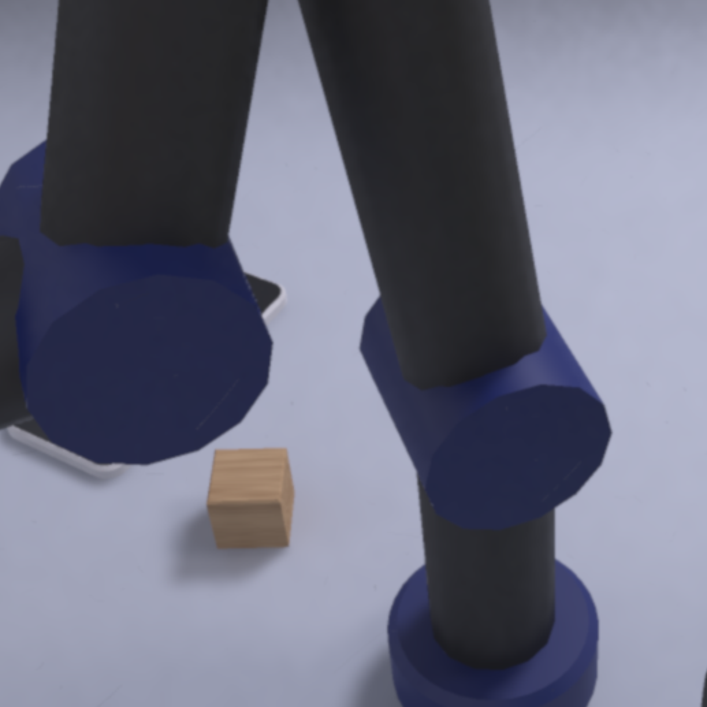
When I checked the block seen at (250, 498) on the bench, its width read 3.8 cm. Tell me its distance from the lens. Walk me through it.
True span = 3.8 cm (from the question)
Endpoints: (208, 497), (293, 497)
Span in the image = 293 - 208 = 85 px
Focal length ≈ 1510 px
Distance = focal length * true span / span in the image = 1510 * 3.8 / 85 = 67.5 cm
